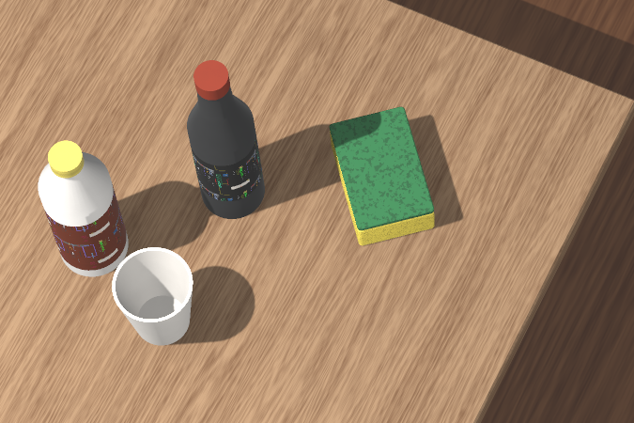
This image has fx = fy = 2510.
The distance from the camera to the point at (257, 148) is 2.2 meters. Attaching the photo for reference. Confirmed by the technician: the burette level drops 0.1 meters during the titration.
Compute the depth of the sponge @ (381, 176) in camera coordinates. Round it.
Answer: 2.2 meters
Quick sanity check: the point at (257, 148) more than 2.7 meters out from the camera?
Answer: no
